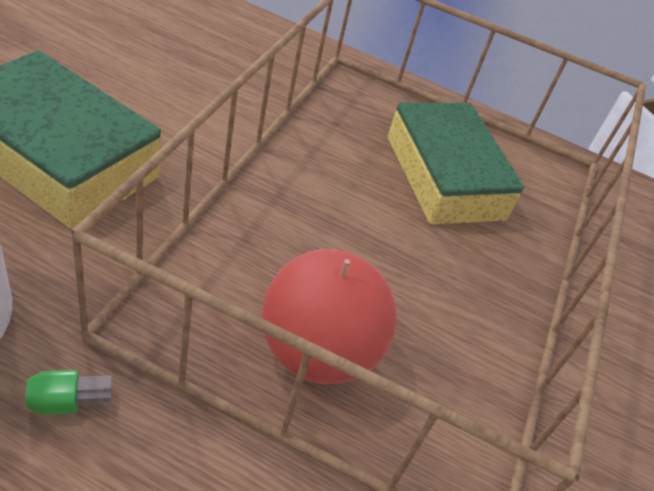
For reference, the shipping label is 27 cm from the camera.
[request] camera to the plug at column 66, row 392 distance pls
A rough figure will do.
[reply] 31 cm
